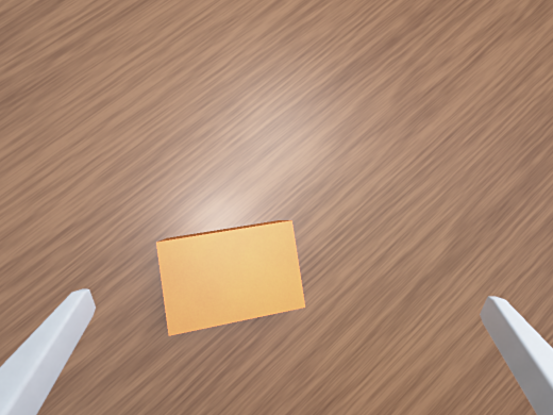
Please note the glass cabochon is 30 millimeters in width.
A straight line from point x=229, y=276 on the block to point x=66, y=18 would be 201 millimeters long.
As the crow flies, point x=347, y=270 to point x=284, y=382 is 88 millimeters.
